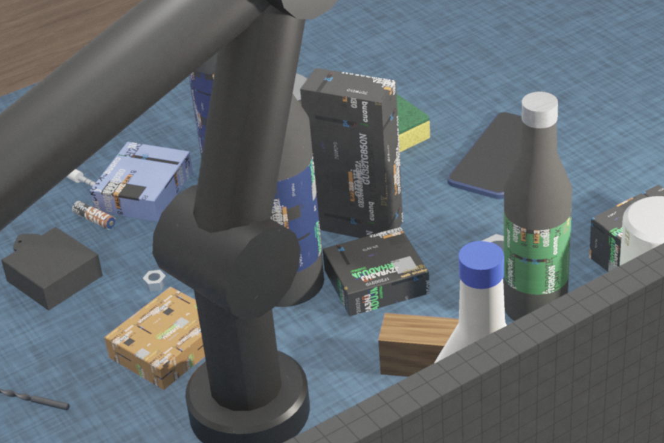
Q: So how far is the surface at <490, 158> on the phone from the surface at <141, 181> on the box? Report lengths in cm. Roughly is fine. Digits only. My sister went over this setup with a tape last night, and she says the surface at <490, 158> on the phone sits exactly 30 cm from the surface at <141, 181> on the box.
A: 30
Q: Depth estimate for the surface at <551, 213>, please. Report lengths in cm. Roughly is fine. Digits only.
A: 105
